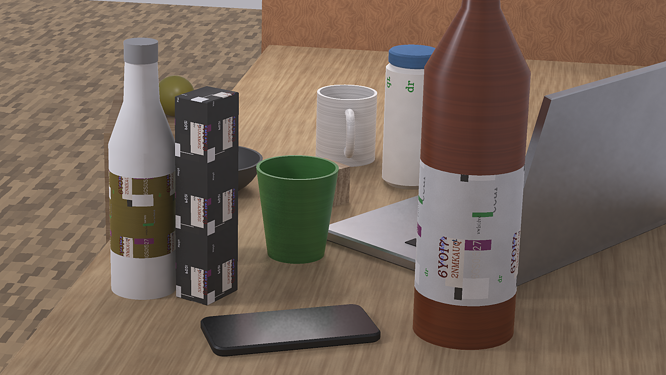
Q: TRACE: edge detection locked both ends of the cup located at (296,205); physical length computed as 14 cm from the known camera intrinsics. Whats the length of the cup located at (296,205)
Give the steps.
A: Actual size = 14.0 cm (your figure)
There's nothing to calculate: the length is 14.0 cm.
